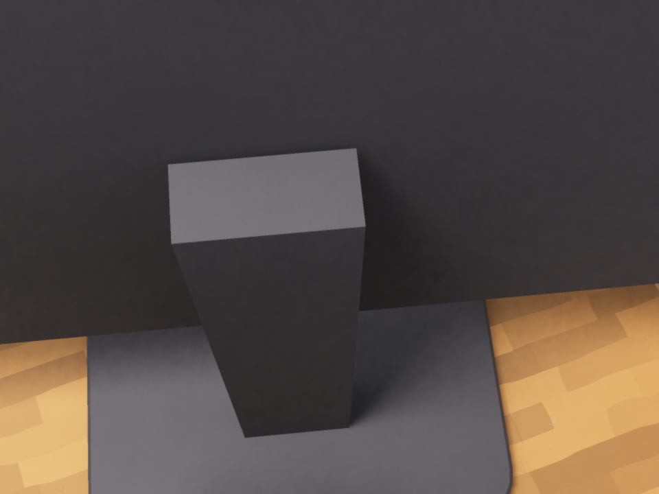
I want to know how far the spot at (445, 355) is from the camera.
About 21.9 inches
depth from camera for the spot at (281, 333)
About 14.9 inches
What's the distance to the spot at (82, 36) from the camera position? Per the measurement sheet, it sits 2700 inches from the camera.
Roughly 9.4 inches. The 2700 inches figure must have the wrong number or unit.
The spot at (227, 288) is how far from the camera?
About 12.9 inches
